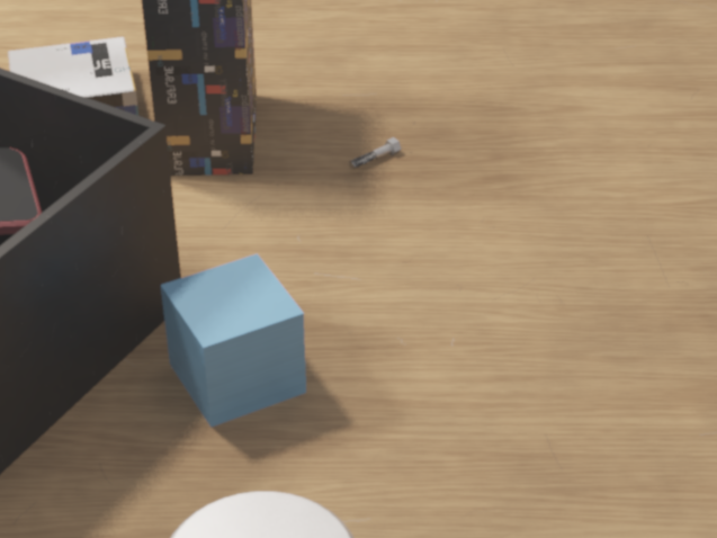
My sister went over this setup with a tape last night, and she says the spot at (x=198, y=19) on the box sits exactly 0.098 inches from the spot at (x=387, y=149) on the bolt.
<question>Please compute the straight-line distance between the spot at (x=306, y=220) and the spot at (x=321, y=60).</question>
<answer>7.4 inches</answer>
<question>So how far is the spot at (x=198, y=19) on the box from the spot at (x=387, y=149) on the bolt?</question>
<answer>About 6.1 inches, going by the photo. Is 0.098 inches a typo?</answer>
